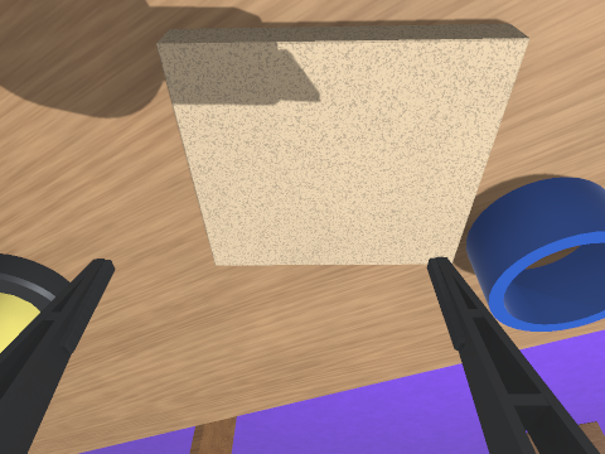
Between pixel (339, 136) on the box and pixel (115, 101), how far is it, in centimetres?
12.1 centimetres
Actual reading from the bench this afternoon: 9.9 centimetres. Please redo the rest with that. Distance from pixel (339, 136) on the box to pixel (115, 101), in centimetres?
9.9 centimetres
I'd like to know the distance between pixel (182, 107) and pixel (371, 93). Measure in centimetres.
7.3 centimetres
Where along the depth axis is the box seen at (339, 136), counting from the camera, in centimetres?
15.7 centimetres
